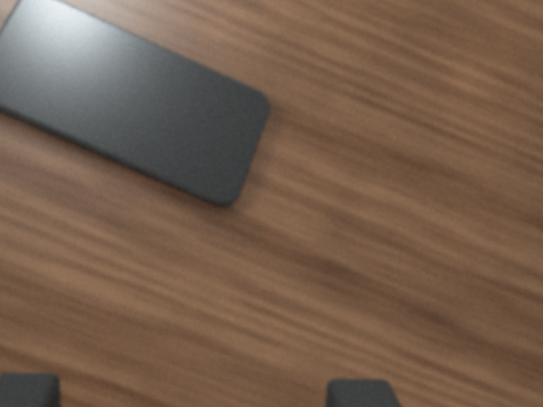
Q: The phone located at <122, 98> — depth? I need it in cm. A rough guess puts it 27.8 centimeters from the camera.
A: I'd say 29.4 centimeters.
